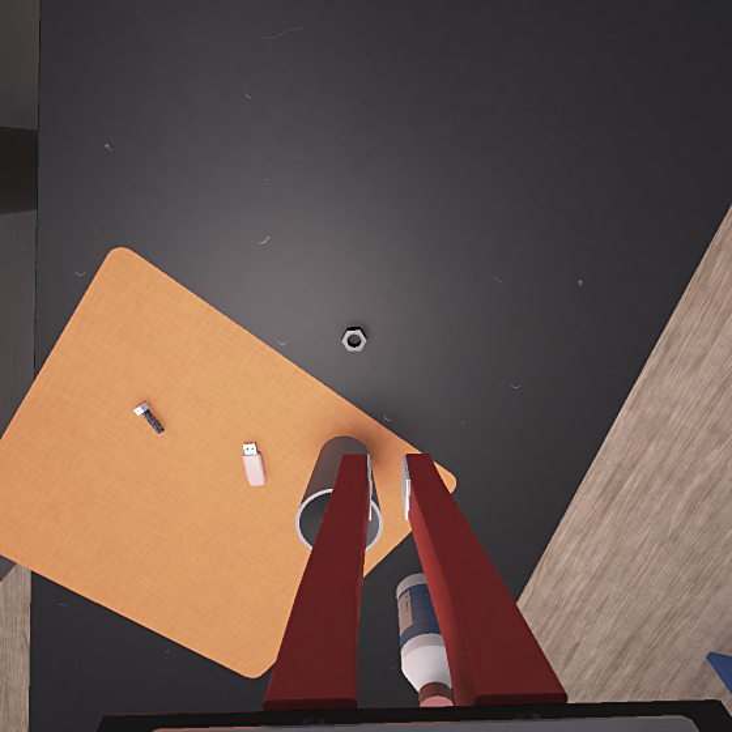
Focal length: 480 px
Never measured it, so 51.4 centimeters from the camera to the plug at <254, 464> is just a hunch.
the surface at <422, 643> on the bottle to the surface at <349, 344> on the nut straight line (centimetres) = 29.6
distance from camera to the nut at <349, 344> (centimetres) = 43.3
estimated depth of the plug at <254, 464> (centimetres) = 47.9
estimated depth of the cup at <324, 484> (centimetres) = 39.1
